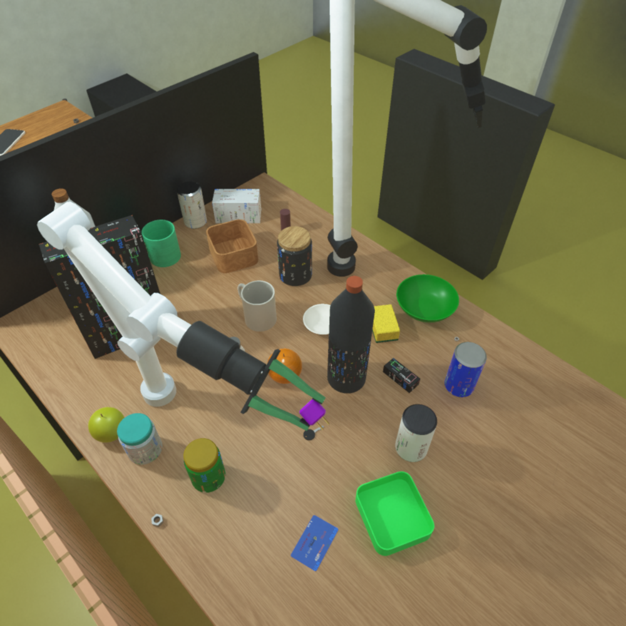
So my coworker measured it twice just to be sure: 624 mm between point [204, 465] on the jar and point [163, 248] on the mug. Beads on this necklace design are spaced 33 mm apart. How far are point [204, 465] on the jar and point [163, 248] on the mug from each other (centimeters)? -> 62.4 cm
